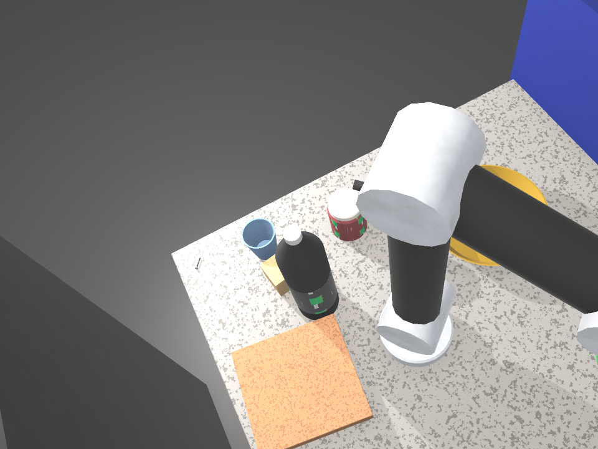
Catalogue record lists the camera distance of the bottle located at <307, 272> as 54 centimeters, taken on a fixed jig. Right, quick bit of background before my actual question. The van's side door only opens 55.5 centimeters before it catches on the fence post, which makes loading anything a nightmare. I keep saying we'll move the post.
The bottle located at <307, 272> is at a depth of 54 centimeters.
